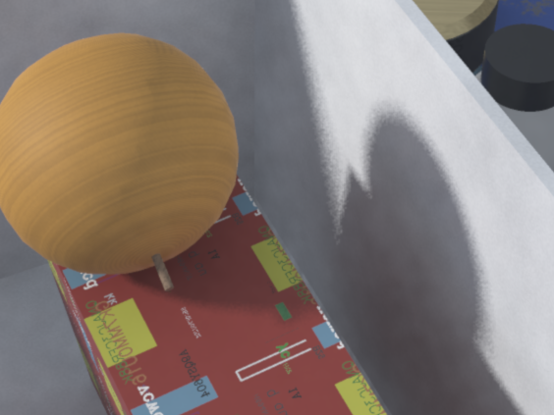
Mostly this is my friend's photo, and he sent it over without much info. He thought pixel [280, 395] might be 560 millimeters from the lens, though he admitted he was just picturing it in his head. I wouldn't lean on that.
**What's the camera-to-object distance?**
410 millimeters

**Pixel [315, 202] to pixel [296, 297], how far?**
112 millimeters

